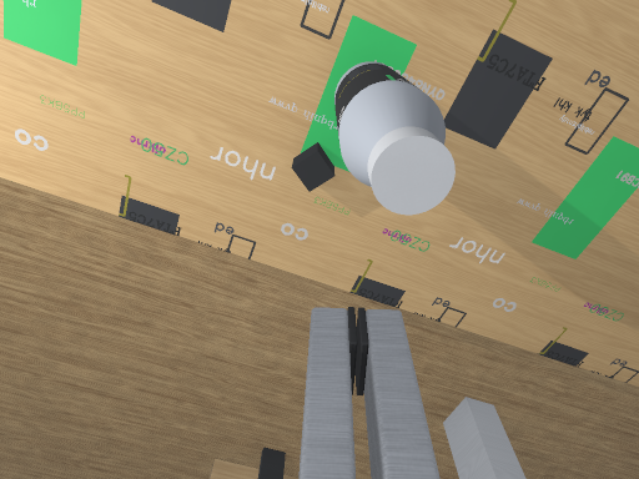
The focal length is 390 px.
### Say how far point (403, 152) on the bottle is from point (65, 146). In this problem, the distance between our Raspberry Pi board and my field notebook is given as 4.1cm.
27.7cm

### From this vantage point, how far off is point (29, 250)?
121.6cm

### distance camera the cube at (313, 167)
27.7cm

